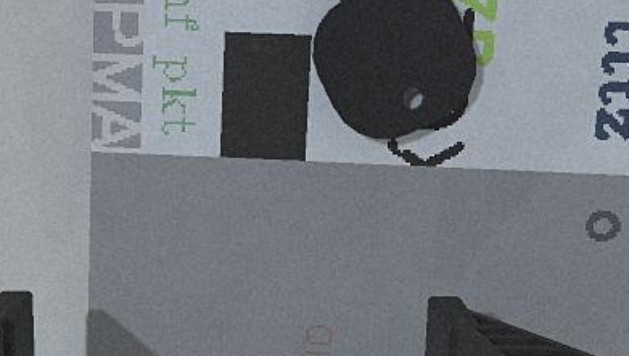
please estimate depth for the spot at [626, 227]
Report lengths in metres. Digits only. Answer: 0.183
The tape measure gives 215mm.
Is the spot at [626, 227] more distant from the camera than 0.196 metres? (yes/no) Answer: yes
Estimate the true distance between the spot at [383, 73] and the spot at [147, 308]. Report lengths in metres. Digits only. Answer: 0.075
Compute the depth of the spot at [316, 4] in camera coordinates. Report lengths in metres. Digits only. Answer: 0.204
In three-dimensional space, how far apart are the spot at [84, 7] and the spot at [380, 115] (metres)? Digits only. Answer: 0.07
